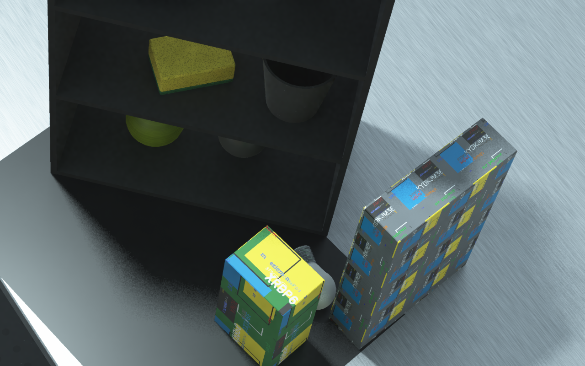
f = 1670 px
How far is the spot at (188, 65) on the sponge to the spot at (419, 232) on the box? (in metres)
0.3 m.
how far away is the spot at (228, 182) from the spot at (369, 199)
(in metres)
0.2 m.
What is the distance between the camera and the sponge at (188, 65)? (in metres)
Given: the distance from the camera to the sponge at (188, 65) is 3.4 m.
3.4 m.
